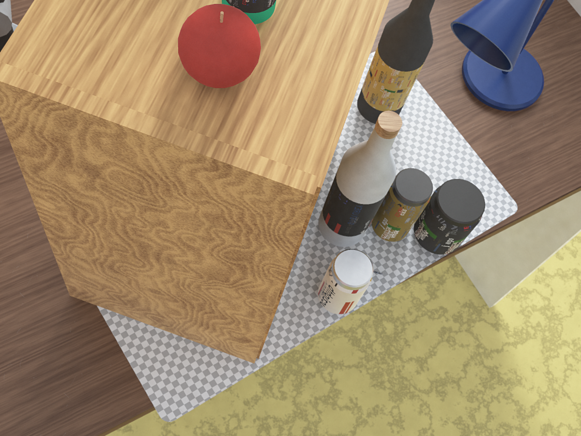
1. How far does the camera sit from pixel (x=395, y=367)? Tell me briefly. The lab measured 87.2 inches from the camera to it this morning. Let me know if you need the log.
Based on your figure, 87.2 inches.
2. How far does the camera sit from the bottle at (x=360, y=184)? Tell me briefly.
41.9 inches from the camera.
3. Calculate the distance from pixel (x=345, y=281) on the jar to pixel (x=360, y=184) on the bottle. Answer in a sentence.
It comes to 5.6 inches.
